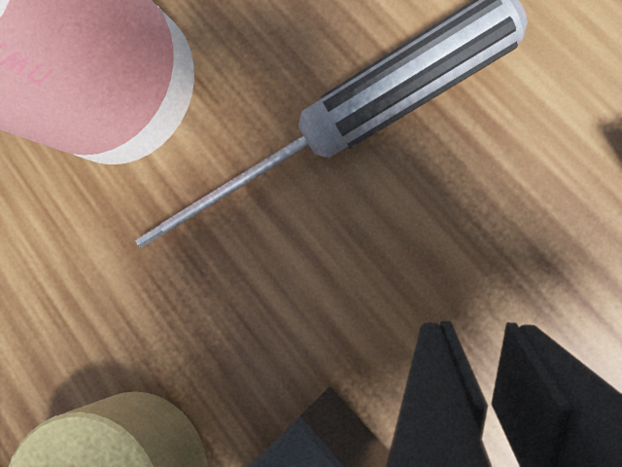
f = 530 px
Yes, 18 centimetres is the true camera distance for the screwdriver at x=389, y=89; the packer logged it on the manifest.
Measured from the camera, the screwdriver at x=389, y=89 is 18 centimetres away.
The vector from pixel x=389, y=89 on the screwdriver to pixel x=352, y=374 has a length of 10 centimetres.
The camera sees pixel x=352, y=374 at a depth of 19 centimetres.
